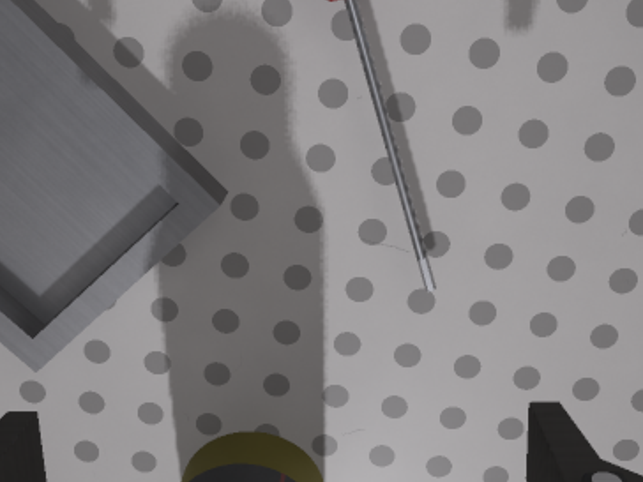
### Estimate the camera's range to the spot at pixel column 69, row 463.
24.3 cm

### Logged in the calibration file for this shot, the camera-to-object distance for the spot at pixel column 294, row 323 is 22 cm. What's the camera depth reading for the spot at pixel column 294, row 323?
22 cm

